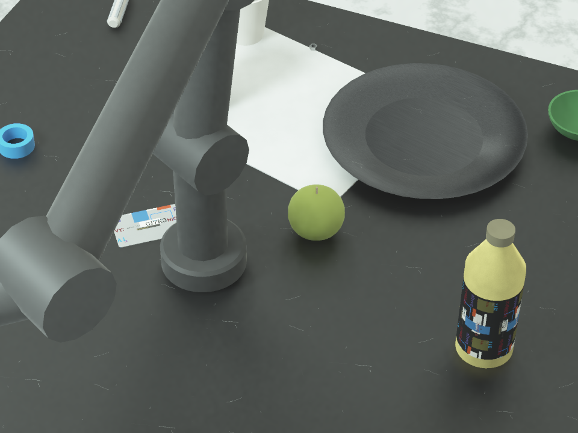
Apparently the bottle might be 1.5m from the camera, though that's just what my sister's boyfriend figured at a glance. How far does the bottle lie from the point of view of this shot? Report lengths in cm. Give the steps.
Actual size ≈ 6.5 cm
Endpoints: (461, 289), (521, 297)
Size in the image = sqrt((521 - 461)^2 + (297 - 289)^2) = 61 px
Focal length ≈ 1510 px
Distance = focal length * actual size / size in the image = 1510 * 6.5 / 61 = 160.9 cm
